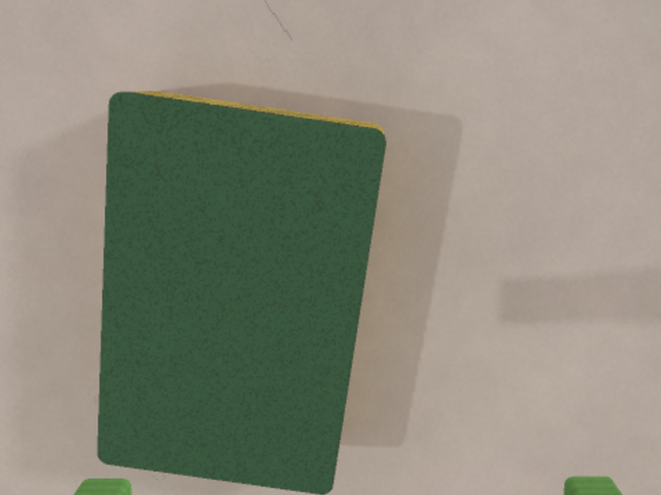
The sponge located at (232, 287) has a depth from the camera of 174 mm.
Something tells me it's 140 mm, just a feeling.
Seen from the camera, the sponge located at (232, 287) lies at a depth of 174 mm.
